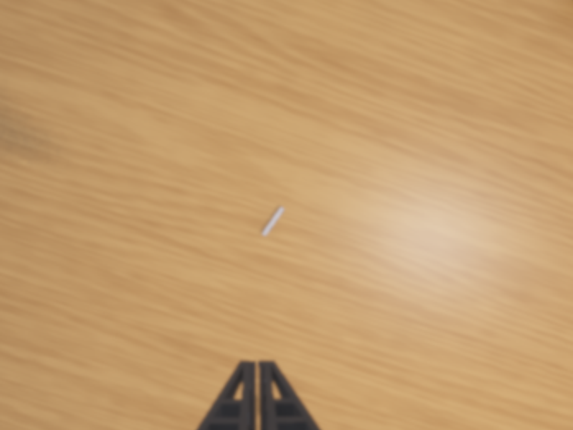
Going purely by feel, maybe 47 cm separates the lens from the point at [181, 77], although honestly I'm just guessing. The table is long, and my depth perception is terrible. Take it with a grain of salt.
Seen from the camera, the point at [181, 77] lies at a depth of 40 cm.
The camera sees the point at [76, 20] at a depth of 39 cm.
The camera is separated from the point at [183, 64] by 40 cm.
